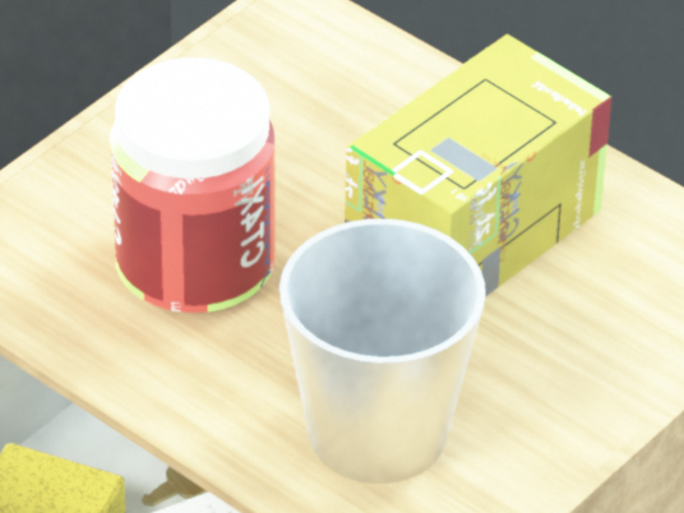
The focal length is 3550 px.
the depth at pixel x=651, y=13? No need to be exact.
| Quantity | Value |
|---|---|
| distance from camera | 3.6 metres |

3.6 metres

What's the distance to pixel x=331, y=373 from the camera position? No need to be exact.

1.5 metres

